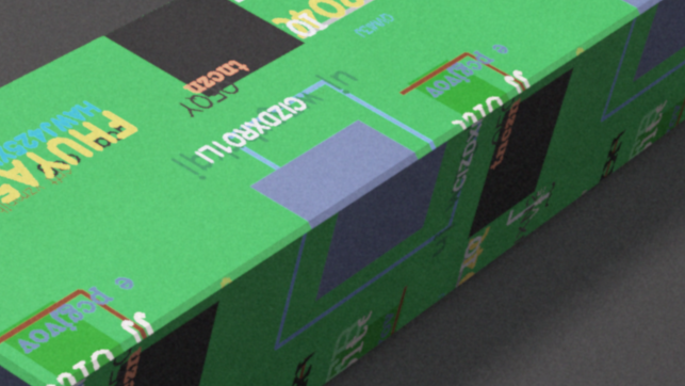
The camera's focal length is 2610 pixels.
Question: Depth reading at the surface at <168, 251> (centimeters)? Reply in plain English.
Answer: In camera coordinates, the surface at <168, 251> has a depth of 33.4 cm.

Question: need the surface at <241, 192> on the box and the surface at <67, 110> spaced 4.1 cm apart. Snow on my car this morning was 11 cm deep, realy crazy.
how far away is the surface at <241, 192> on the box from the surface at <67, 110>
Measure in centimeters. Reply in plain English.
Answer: The distance from the surface at <241, 192> on the box to the surface at <67, 110> is 2.7 cm.

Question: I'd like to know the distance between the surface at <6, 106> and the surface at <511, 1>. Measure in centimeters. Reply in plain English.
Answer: The distance from the surface at <6, 106> to the surface at <511, 1> is 9.1 cm.

